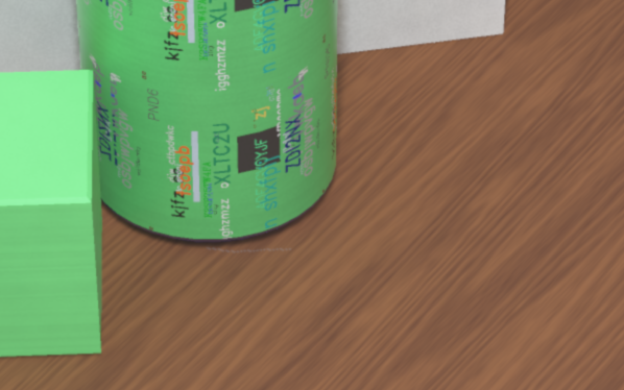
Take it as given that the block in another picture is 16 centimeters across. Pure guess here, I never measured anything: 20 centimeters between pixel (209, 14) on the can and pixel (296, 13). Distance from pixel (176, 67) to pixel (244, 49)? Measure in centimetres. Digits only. 1.9
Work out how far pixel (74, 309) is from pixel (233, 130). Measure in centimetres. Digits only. 6.7
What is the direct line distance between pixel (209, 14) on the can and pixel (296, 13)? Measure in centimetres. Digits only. 2.7
